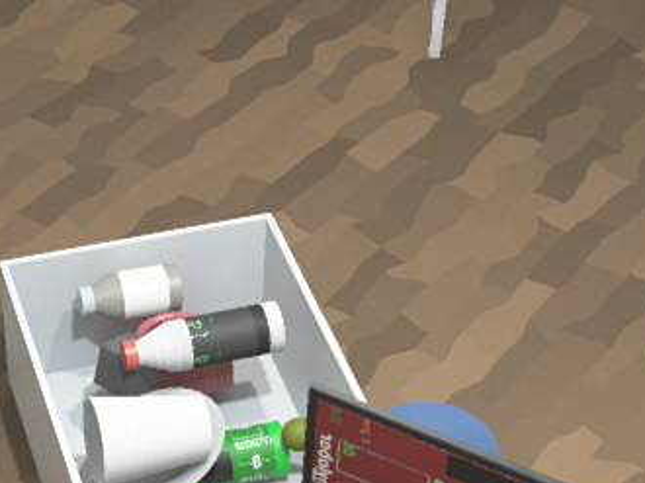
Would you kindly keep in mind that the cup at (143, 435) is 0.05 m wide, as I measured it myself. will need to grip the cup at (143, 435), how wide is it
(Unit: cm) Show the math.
Physical span = 5.0 cm (from the question)
Answer: 5.0 cm
